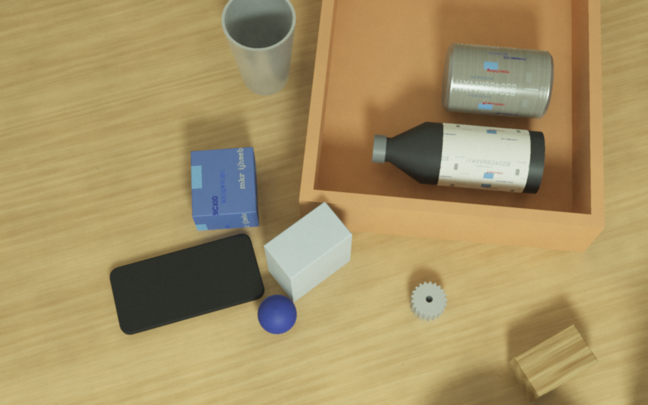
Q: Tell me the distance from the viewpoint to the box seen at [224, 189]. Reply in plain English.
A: Measured from the camera, the box seen at [224, 189] is 922mm away.
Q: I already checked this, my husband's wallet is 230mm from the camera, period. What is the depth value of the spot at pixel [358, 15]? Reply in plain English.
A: Along the camera's viewing axis, the spot at pixel [358, 15] is 1047mm out.
